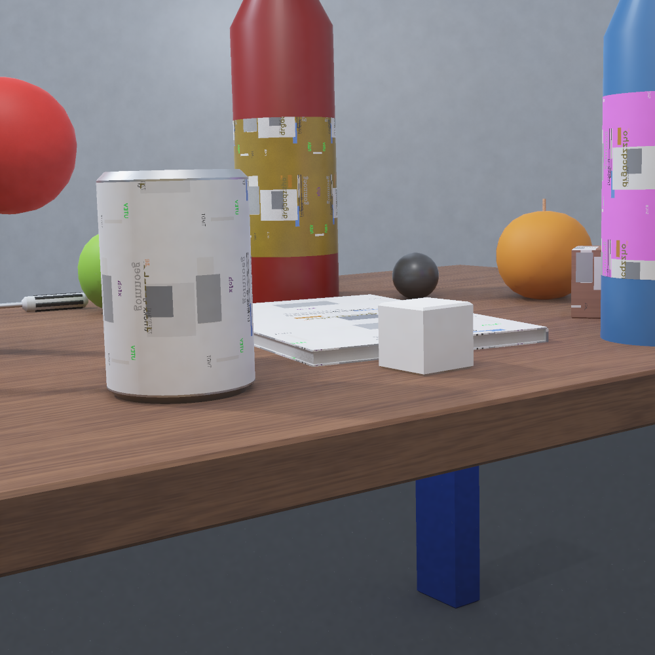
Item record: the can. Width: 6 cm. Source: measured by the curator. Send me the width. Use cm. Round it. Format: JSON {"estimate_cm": 6}
